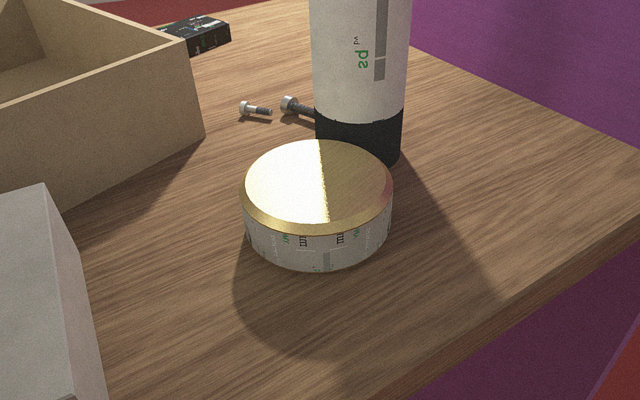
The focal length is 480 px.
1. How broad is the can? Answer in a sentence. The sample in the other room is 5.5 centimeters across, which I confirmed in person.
Edge to edge, the can spans 7.9 centimeters.
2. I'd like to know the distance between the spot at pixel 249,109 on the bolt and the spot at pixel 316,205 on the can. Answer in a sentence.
Measured in 3D, the distance from the spot at pixel 249,109 on the bolt to the spot at pixel 316,205 on the can is 16.9 centimeters.
